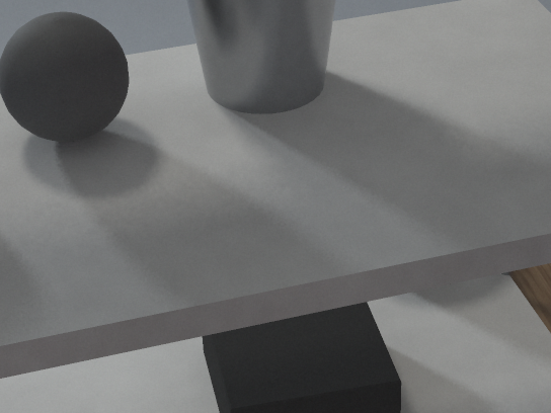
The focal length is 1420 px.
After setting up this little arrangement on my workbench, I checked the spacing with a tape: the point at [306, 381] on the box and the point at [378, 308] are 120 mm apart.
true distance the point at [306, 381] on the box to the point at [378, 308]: 120 mm
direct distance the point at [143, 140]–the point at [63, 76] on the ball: 52 mm
